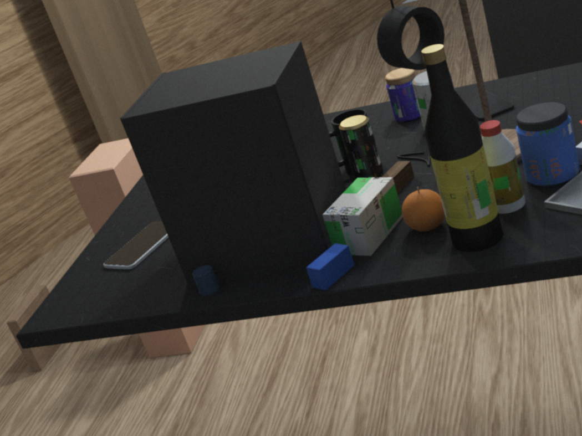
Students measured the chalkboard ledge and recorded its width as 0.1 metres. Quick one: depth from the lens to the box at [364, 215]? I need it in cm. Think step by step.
Actual size ≈ 9.5 cm
Edges: (343, 193), (387, 235)
Size in the image = √((387 - 343)² + (235 - 193)²) = 61 px
Focal length ≈ 910 px
Distance from the camera = focal length × actual size / size in the image = 910 × 9.5 / 61 = 141.7 cm
